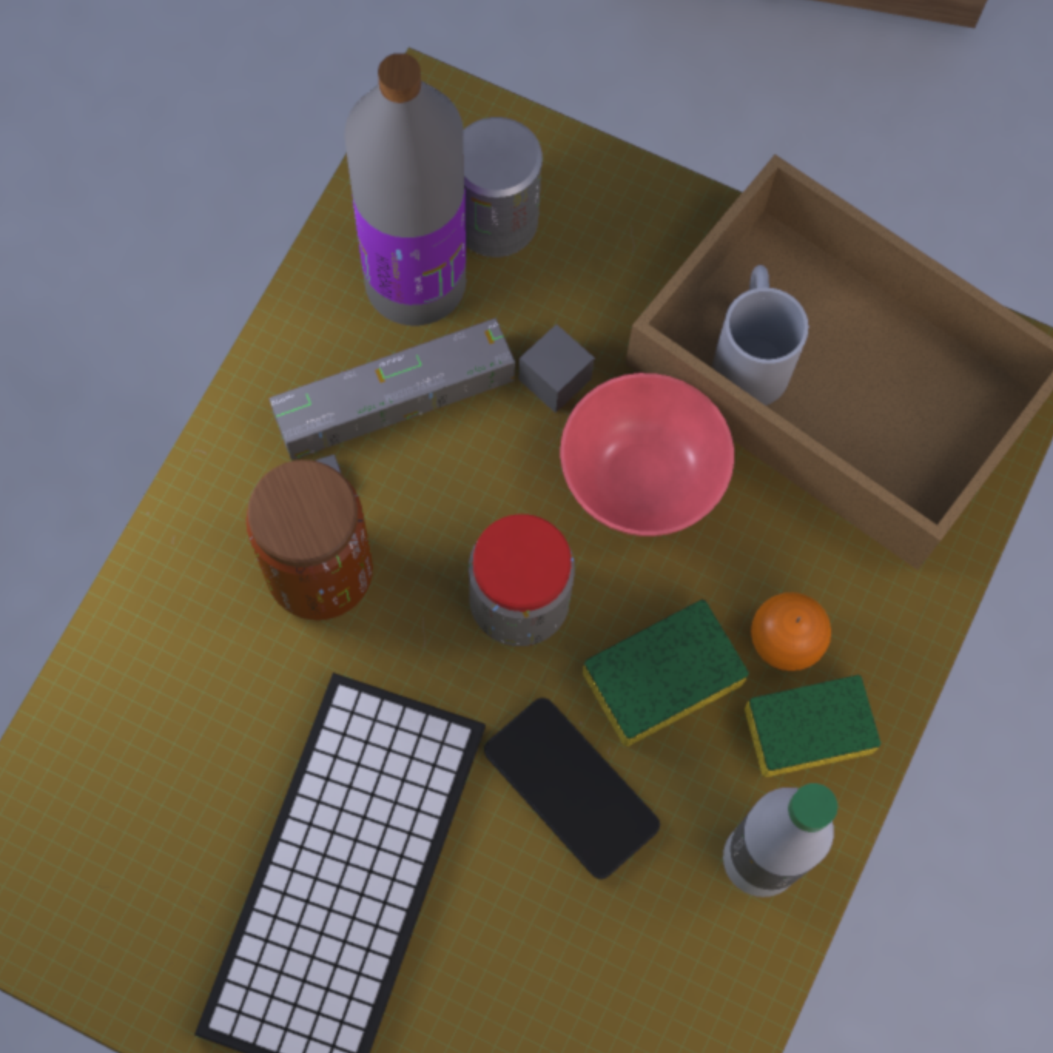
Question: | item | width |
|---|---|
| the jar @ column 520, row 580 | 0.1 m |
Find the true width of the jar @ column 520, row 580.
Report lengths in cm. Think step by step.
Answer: Actual size = 10.0 cm (from the question)
So the width is 10.0 cm.
